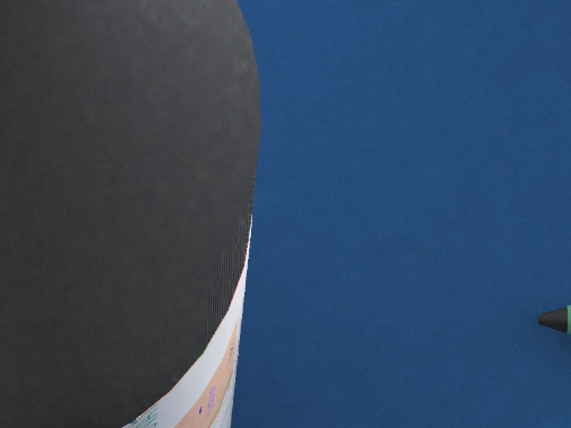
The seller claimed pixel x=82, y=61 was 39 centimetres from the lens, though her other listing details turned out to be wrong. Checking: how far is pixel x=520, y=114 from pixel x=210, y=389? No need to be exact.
roughly 16 centimetres

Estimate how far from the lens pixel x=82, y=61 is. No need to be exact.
roughly 53 centimetres

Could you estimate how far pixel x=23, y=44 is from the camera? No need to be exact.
roughly 51 centimetres

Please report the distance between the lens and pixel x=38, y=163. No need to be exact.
roughly 53 centimetres

